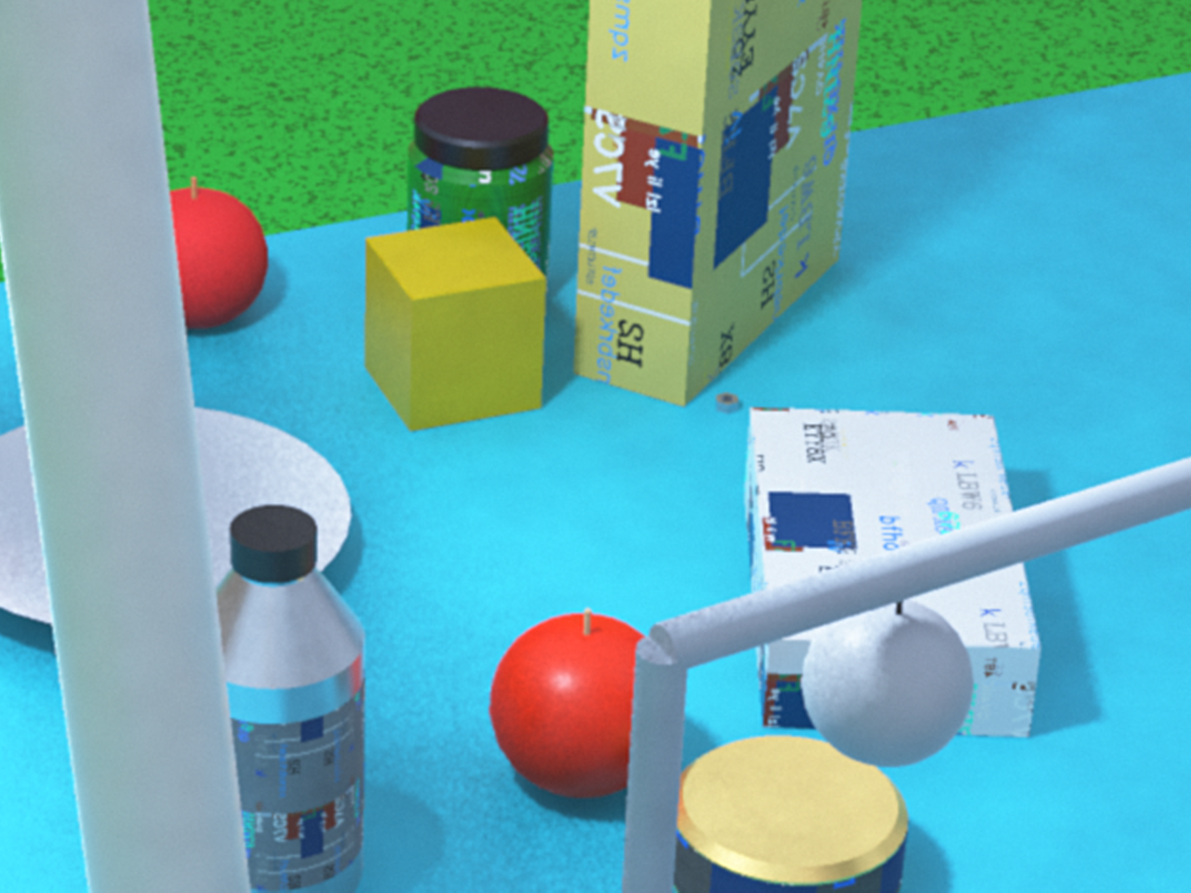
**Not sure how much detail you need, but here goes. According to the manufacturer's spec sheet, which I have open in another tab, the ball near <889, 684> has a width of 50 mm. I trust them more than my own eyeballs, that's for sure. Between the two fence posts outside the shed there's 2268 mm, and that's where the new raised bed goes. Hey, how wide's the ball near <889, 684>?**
50 mm

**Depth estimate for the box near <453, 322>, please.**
1781 mm

